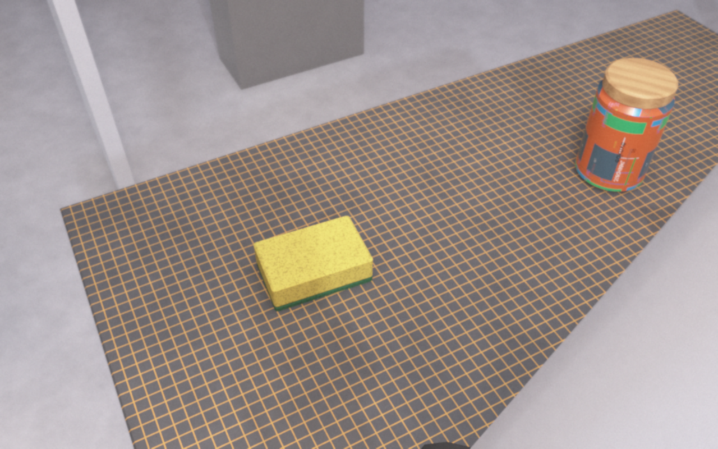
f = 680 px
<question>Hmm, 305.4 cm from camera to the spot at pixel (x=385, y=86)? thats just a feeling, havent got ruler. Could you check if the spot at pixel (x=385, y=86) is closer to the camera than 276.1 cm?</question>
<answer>yes</answer>
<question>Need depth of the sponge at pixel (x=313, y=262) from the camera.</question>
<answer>59 cm.</answer>
